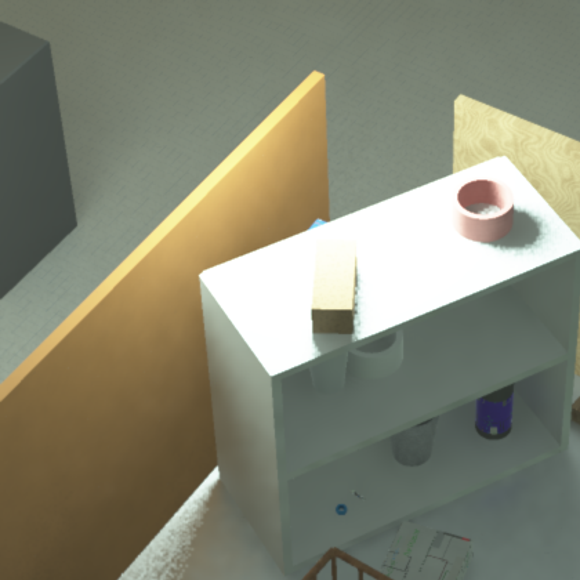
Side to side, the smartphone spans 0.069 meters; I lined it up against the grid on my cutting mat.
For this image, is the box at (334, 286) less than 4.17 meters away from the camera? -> yes
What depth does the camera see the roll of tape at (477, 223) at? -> about 3.15 meters
